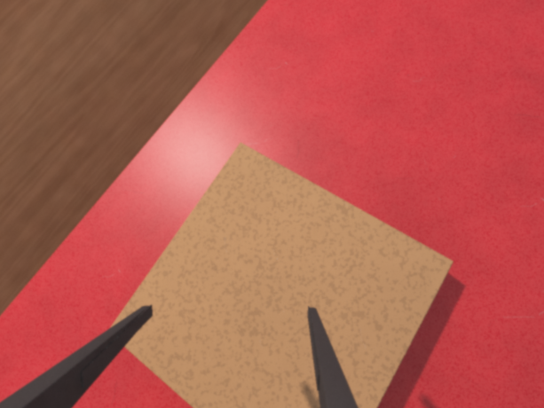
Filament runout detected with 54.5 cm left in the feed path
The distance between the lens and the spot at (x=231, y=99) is 30.5 cm.
